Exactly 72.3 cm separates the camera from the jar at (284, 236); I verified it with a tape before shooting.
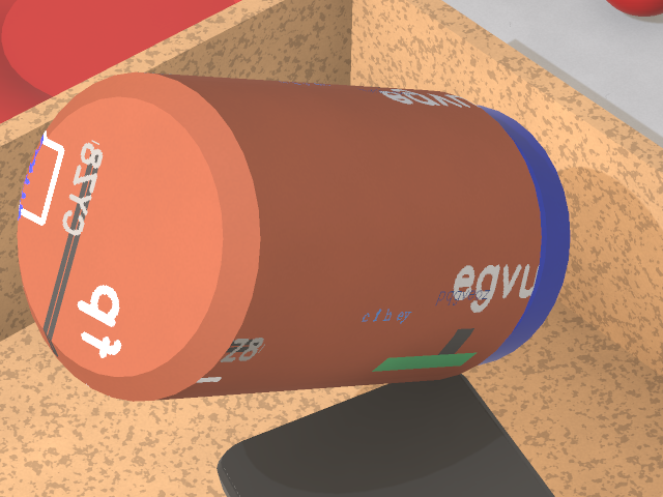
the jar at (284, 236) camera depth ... 72.3 cm.
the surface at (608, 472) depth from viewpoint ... 89.2 cm.
